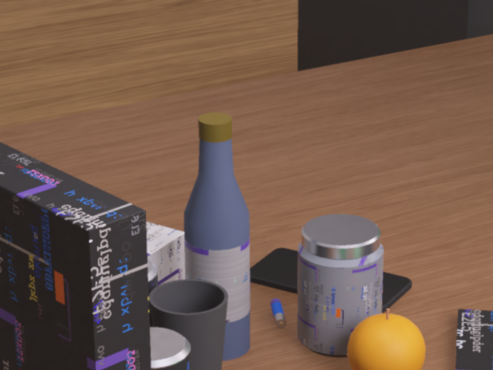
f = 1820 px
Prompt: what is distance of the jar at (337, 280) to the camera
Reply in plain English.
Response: Depth: 1.68 m.

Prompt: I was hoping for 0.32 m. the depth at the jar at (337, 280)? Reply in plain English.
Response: The jar at (337, 280) sits about 1.68 m away.

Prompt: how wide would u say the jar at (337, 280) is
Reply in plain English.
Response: It's about 0.08 m across.

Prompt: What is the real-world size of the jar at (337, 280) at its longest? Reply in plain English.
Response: It's about 0.13 m long.

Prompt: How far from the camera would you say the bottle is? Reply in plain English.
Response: It's about 1.65 m away.

